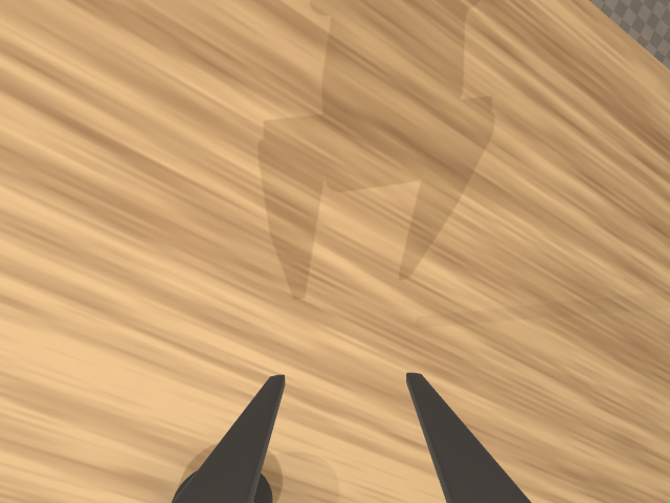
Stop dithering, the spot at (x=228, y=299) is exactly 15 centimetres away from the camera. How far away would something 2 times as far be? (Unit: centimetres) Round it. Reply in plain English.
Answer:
Going by the figure you gave, it's 30 centimetres.
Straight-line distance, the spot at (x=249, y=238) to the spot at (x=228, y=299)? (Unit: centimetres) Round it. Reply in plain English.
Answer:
Measured point to point, the spot at (x=249, y=238) and the spot at (x=228, y=299) are 3 centimetres apart.
